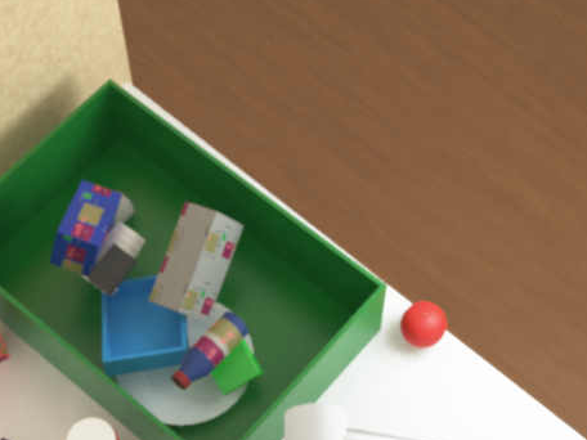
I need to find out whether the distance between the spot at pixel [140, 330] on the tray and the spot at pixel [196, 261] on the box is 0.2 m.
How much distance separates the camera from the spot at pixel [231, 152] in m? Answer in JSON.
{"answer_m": 3.13}

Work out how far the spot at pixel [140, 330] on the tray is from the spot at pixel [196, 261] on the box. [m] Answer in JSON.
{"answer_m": 0.17}

